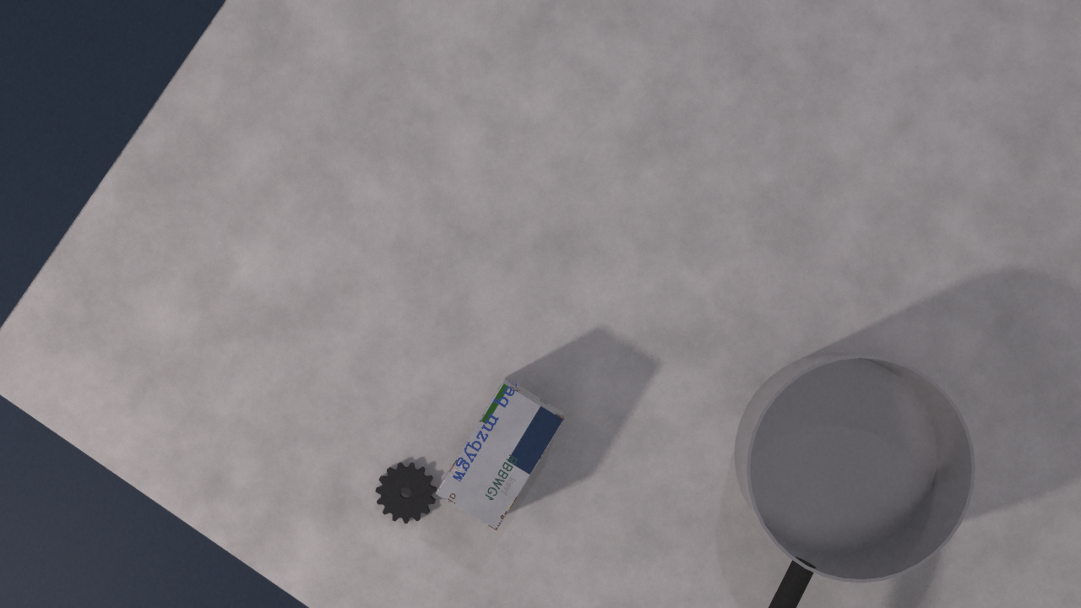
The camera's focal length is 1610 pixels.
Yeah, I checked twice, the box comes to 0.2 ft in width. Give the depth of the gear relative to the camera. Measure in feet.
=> 4.7 ft.
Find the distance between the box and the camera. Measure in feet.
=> 4.5 ft.
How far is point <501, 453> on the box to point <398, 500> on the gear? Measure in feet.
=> 0.4 ft.
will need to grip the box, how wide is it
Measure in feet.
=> 0.2 ft.
